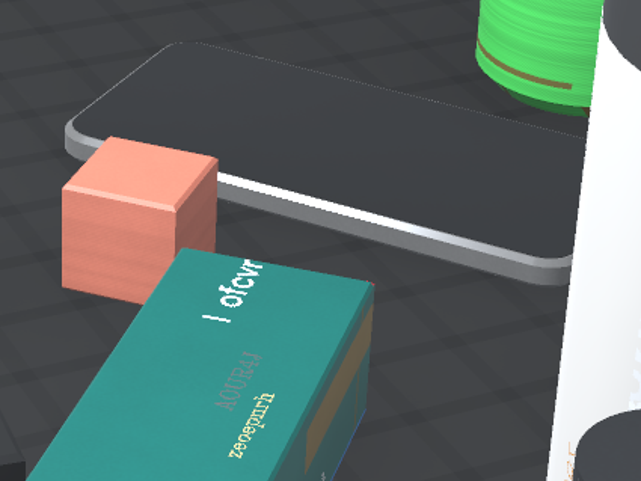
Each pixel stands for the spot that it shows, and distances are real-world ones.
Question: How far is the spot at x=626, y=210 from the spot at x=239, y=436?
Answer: roughly 128 mm

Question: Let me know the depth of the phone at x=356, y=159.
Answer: roughly 659 mm

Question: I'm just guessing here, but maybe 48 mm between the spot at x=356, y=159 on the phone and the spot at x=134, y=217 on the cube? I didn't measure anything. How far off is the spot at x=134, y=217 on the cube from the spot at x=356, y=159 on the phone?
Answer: roughly 88 mm

